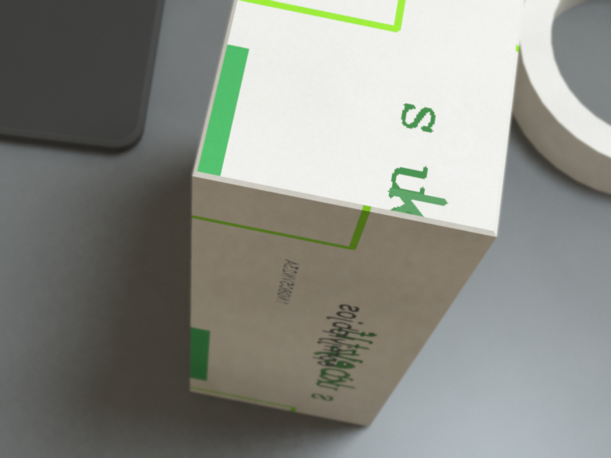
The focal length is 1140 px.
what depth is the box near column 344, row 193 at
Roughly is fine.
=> About 9 inches.
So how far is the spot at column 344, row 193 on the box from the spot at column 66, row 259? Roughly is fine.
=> About 7 inches.
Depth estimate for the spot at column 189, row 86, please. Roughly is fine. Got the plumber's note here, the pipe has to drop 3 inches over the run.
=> About 16 inches.
